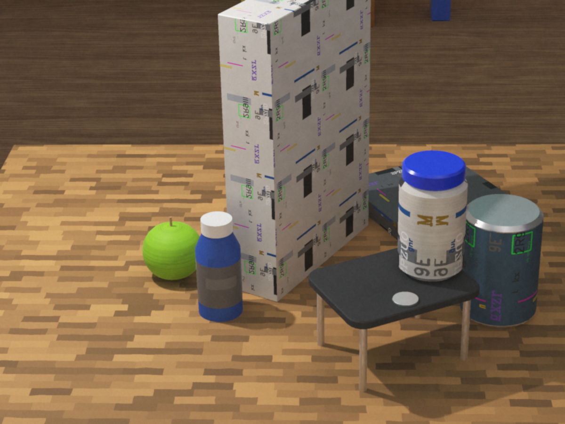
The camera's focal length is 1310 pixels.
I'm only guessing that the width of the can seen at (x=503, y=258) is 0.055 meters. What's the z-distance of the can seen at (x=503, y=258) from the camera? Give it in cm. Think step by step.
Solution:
Physical span ≈ 7.1 cm
Edges: (464, 258), (539, 263)
Span in the image = √((539 − 464)² + (263 − 258)²) = 75 px
Depth = focal length × physical span / span in the image = 1310 × 7.1 / 75 = 124.0 cm
